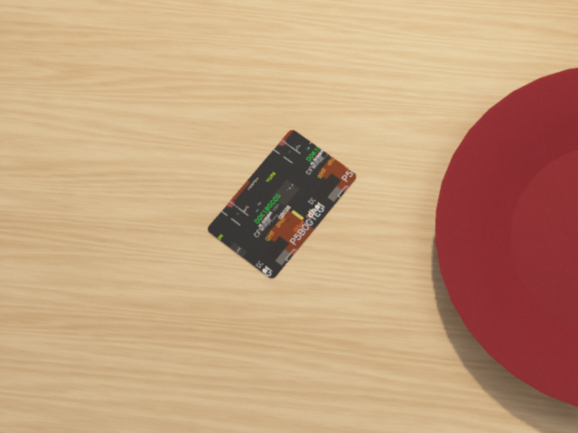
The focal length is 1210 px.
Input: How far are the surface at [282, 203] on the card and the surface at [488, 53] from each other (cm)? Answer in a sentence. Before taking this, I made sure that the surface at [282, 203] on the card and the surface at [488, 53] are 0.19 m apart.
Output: Taking depth into account, the surface at [282, 203] on the card and the surface at [488, 53] are 19 cm apart.
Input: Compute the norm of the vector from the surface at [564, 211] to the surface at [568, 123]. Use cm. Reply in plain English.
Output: Straight-line distance, the surface at [564, 211] to the surface at [568, 123]: 6.5 cm.
